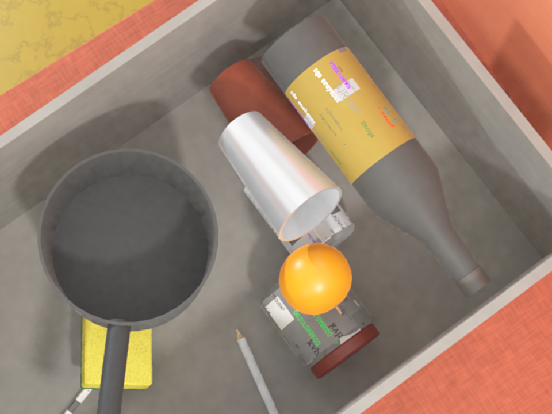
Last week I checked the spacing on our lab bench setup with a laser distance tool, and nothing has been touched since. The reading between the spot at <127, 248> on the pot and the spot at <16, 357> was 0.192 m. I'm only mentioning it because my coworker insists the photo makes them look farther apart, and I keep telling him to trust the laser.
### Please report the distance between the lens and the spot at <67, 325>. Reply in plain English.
Depth: 1.214 m.

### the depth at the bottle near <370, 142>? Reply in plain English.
It's 1.032 m away.

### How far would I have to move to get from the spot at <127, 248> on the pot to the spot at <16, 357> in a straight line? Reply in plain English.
0.192 m

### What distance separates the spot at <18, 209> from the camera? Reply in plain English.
1.211 m.

